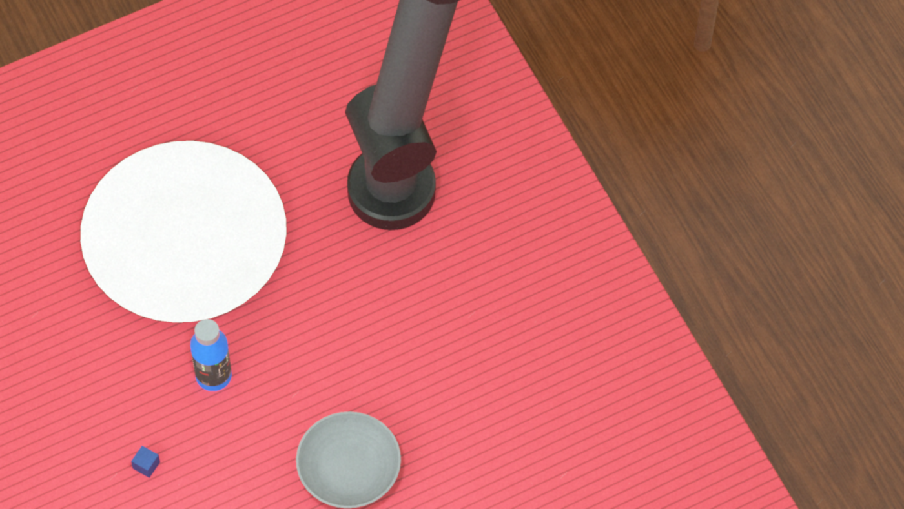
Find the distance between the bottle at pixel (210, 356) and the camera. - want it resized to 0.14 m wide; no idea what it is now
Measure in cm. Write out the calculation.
True size ≈ 4.5 cm
Edges: (192, 358), (228, 352)
Apparent size = sqrt((228 - 192)^2 + (358 - 352)^2) = 36 px
Focal length ≈ 2750 px
Distance from the camera = focal length * true size / apparent size = 2750 * 4.5 / 36 = 343.8 cm
